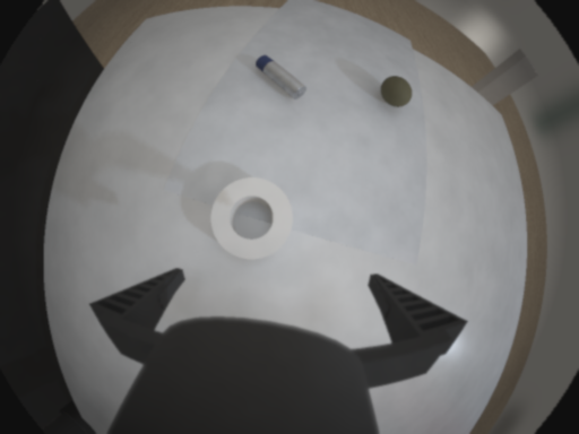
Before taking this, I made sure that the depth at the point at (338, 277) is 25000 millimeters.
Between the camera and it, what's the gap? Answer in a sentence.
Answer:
Roughly 168 millimeters. The 25000 millimeters figure must have the wrong number or unit.
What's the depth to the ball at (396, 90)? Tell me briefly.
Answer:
Looks like 173 millimeters.
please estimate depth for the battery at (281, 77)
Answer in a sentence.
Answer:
The camera is 171 millimeters from the battery at (281, 77).
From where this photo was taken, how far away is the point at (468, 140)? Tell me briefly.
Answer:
Approximately 228 millimeters.
